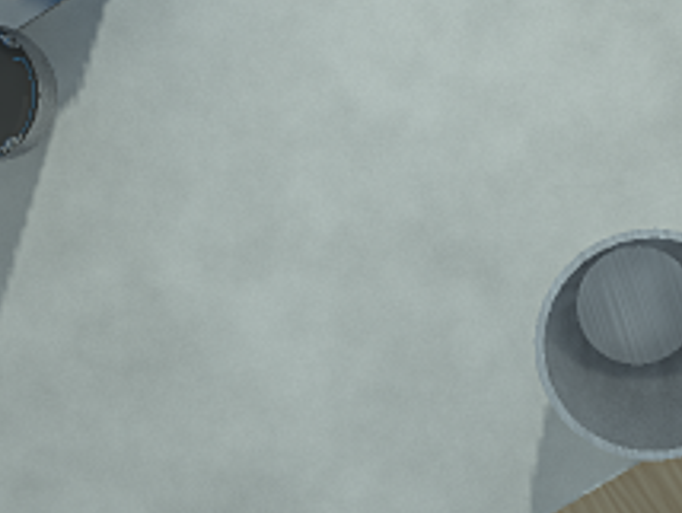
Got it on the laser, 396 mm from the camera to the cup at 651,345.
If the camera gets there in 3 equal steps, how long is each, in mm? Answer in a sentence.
That comes to 132 mm.

